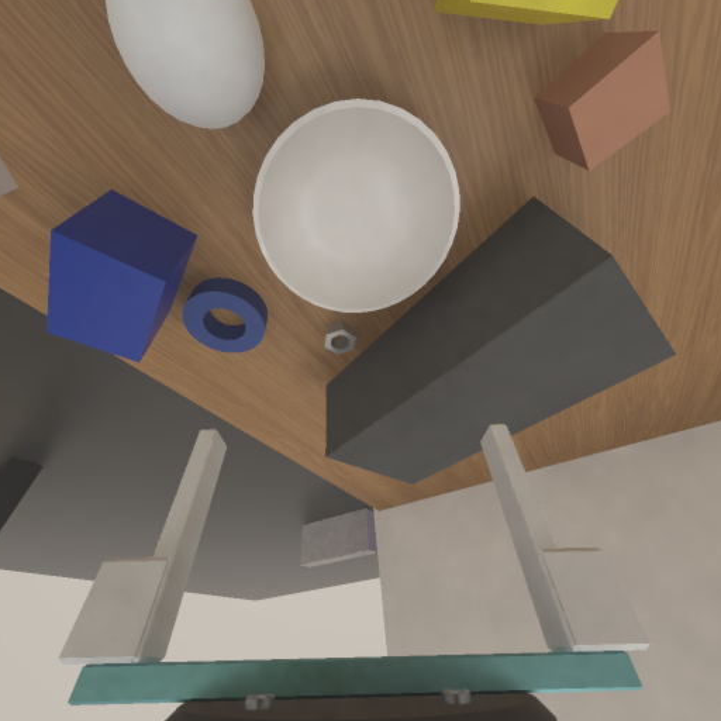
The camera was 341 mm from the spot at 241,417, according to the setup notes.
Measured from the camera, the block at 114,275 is 154 mm away.
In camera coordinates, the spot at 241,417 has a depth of 341 mm.
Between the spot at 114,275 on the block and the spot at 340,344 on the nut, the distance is 156 mm.
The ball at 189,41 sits 103 mm from the camera.
